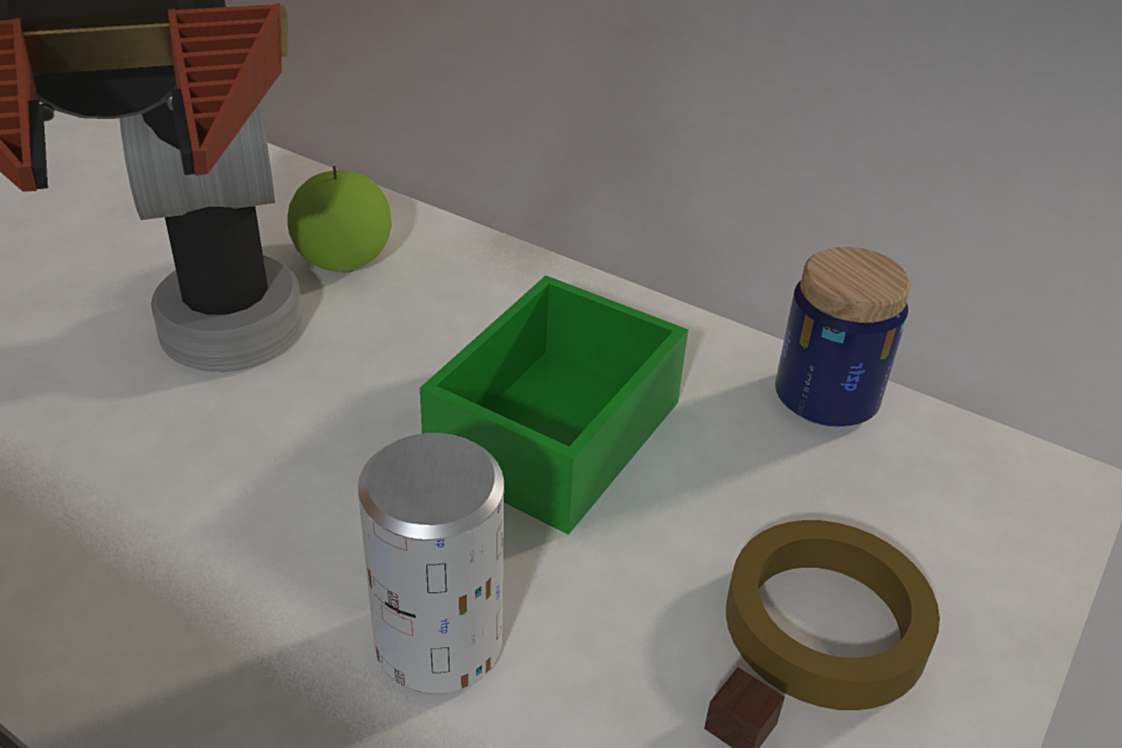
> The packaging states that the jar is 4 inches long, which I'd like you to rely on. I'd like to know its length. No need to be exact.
4 inches
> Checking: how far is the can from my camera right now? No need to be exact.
17 inches
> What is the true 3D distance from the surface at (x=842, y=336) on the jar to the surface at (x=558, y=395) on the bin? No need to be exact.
7 inches
